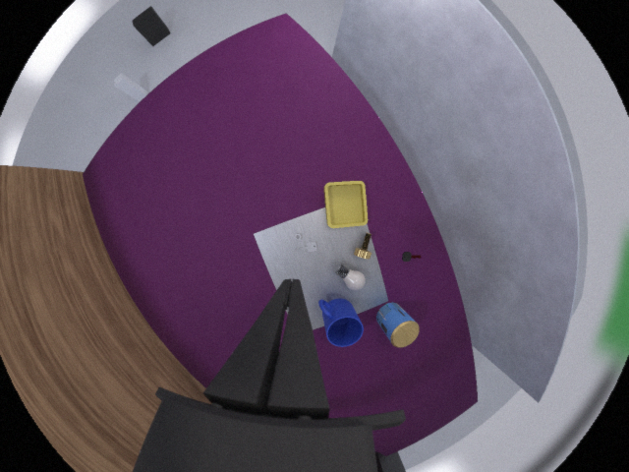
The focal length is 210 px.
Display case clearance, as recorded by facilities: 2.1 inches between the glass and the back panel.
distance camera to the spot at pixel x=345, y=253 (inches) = 19
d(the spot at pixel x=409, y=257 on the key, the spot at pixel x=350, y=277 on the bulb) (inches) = 7
